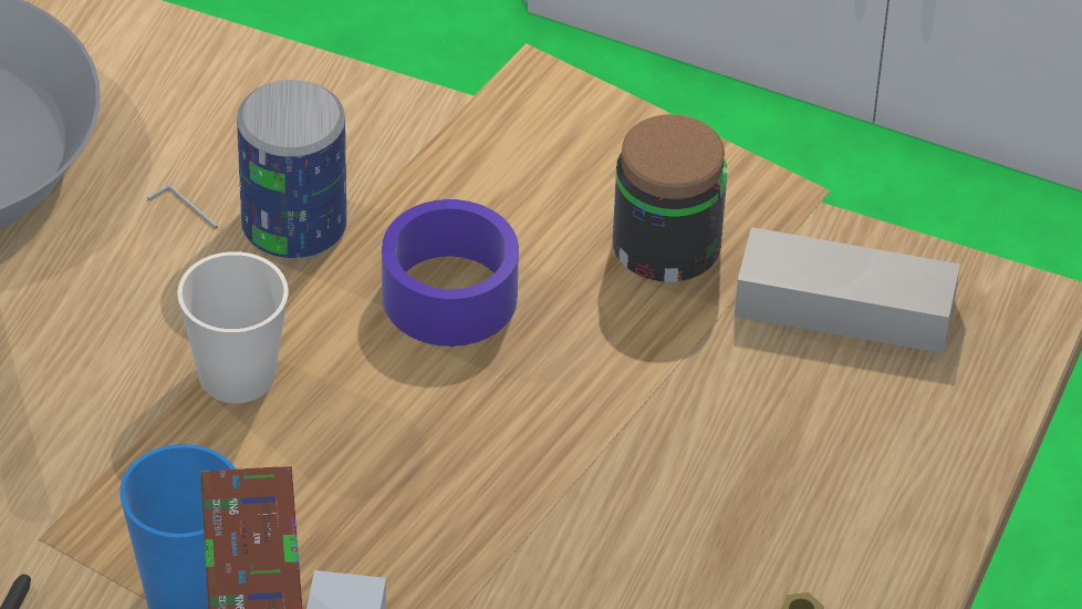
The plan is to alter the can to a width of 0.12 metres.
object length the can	0.13 metres
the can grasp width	0.07 metres
